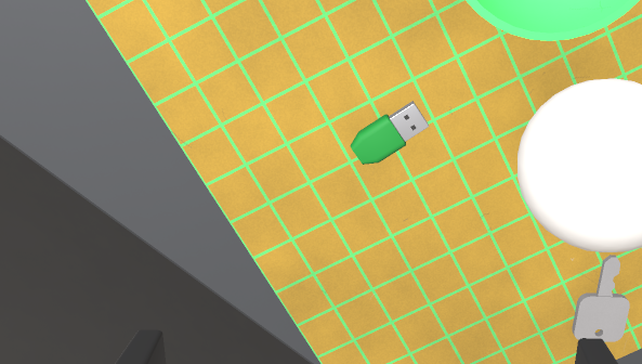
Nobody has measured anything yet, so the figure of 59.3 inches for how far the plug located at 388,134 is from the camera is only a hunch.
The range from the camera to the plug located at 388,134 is 11.1 inches.
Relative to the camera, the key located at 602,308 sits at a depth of 12.4 inches.
